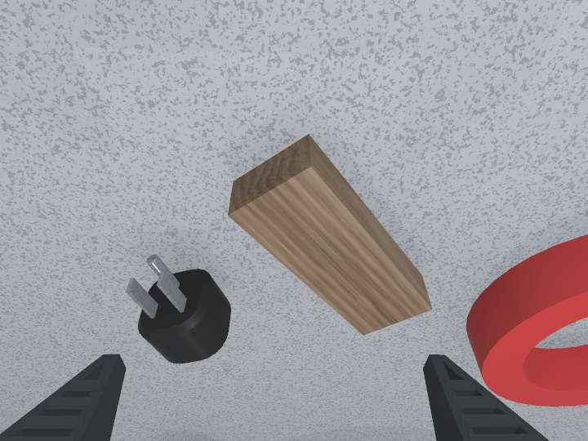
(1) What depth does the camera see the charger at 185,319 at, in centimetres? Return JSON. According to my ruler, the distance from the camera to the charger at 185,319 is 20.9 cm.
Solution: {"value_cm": 20.9}
